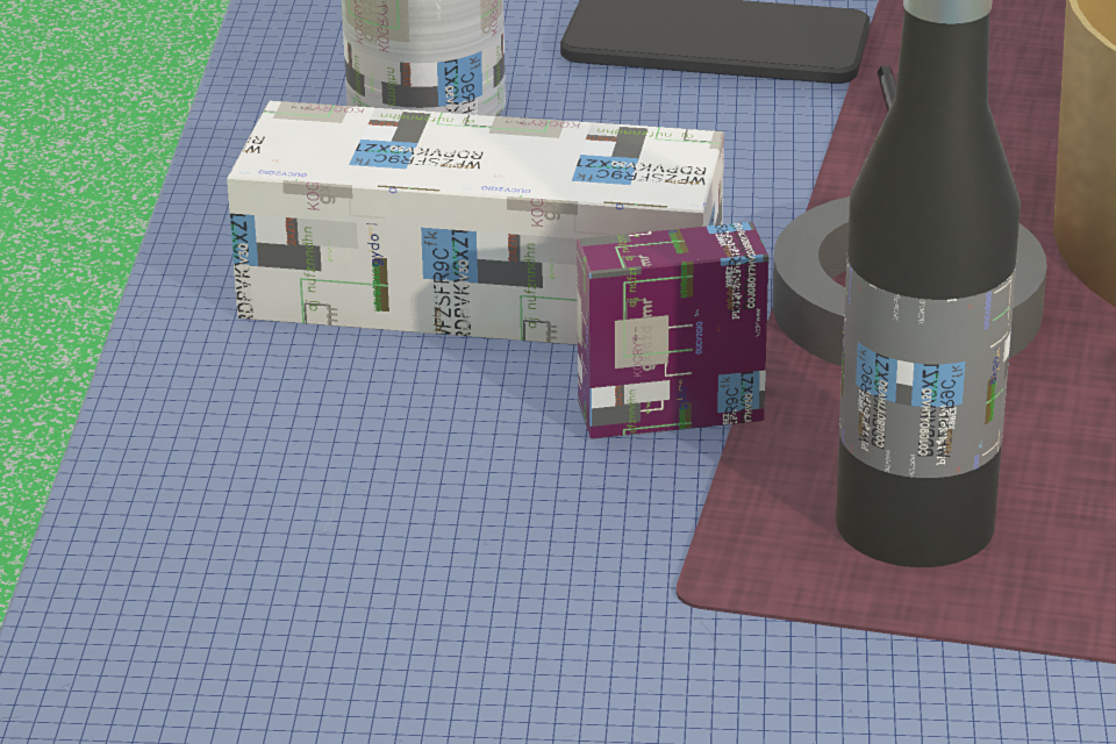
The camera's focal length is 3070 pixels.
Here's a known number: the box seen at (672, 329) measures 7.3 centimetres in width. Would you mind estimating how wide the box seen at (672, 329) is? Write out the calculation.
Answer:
True span = 7.3 cm, as given
Answer: 7.3 cm
